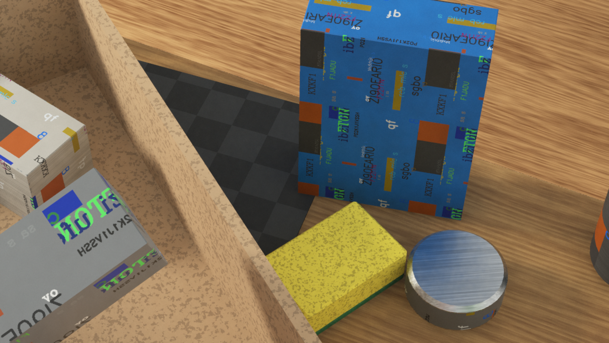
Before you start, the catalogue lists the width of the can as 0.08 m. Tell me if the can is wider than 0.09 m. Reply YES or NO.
NO.
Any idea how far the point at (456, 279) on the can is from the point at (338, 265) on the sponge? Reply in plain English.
It comes to 0.09 m.
